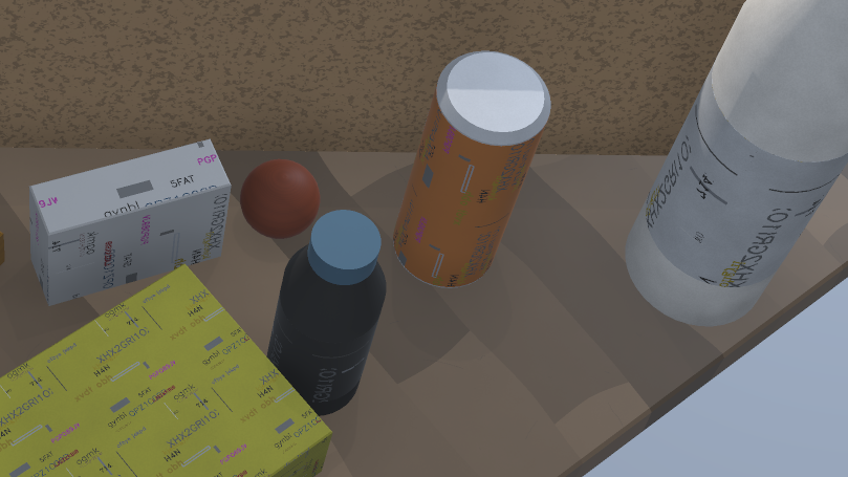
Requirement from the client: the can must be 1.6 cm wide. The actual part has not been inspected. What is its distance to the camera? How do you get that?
True span ≈ 5.1 cm
Endpoints: (417, 150), (520, 189)
Span in pixels = √((520 − 417)² + (189 − 150)²) = 110 px
Focal length ≈ 1720 px
Distance = focal length × true span ÷ span in pixels = 1720 × 5.1 ÷ 110 = 79.7 cm
